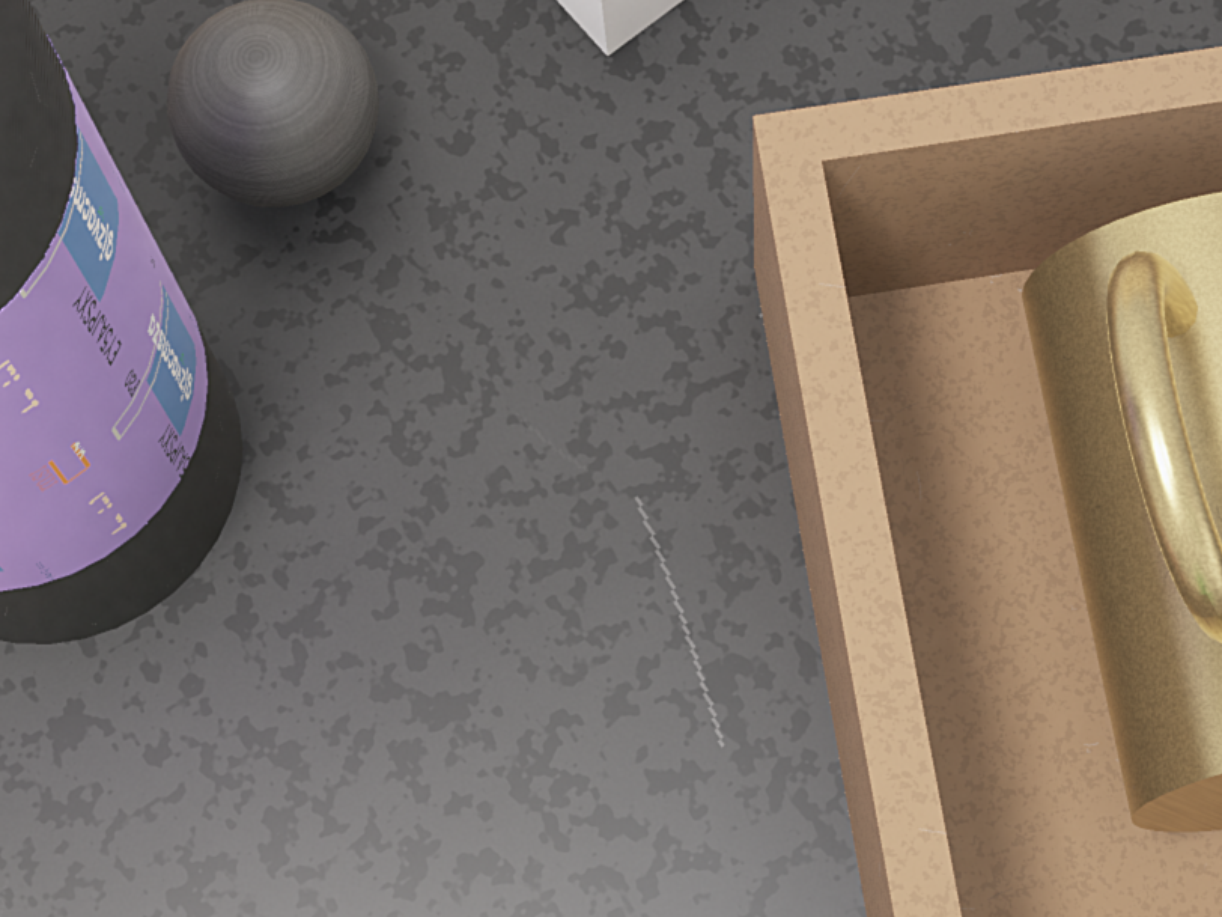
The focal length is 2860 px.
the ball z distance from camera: 56 cm
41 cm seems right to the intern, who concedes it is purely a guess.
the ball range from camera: 56 cm
